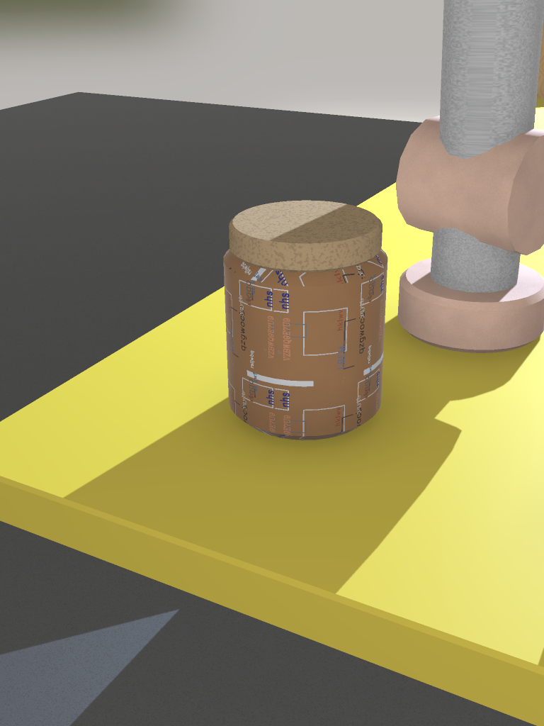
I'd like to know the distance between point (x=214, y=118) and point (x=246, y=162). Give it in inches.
46.2 inches.
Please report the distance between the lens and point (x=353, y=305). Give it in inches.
17.5 inches.
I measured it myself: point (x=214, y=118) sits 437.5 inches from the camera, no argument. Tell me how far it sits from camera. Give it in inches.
437.5 inches.
